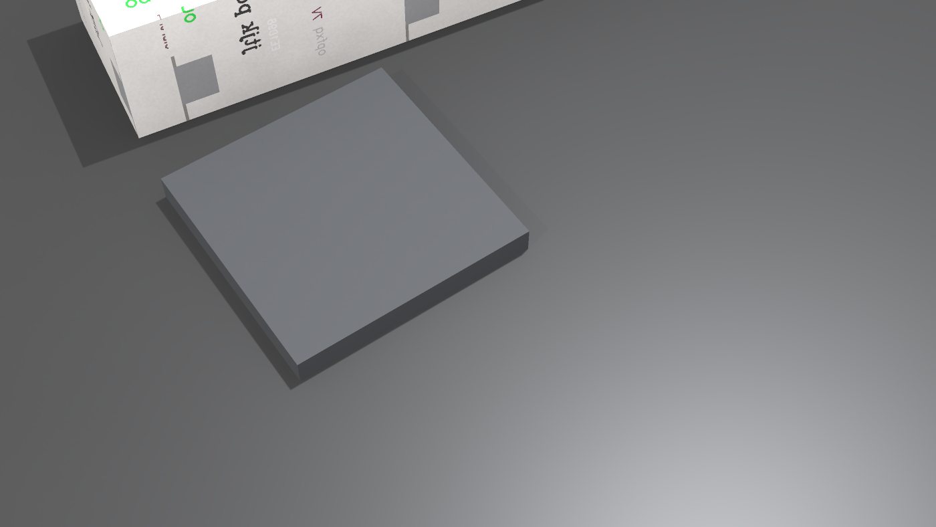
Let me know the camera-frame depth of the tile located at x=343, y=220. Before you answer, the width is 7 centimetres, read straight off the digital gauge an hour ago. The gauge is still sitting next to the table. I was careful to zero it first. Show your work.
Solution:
Real size ~ 7.0 cm (your figure)
Edge pixels: (228, 281), (454, 149)
Size in pixels = sqrt((454 - 228)**2 + (281 - 149)**2) = 262 px
Focal length ~ 1370 px
Distance = focal length * real size / size in pixels = 1370 * 7.0 / 262 = 36.6 cm
